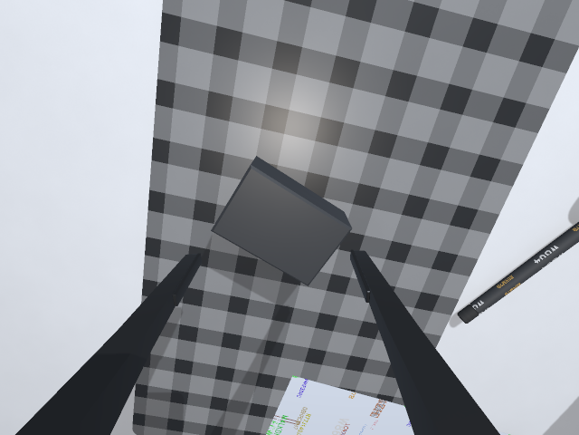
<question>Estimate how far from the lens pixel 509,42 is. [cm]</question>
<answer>18.5</answer>
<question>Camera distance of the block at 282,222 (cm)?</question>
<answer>18.7</answer>
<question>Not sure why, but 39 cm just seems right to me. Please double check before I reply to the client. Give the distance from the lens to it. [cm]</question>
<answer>18.7</answer>
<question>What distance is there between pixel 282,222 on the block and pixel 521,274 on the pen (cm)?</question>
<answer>18.3</answer>
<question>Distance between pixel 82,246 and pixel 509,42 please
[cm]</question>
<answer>31.3</answer>
